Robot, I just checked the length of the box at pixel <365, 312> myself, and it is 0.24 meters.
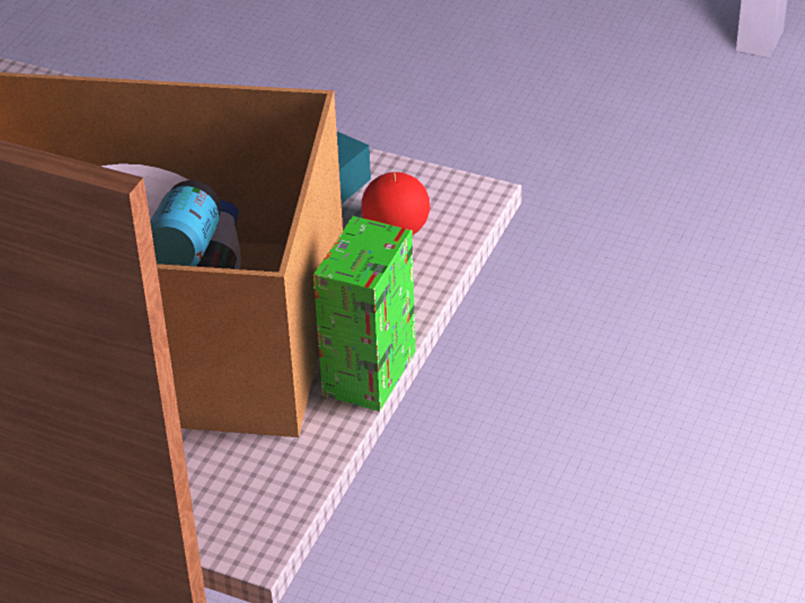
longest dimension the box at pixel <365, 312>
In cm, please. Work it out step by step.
True size = 24.0 cm, as given
Answer: 24.0 cm
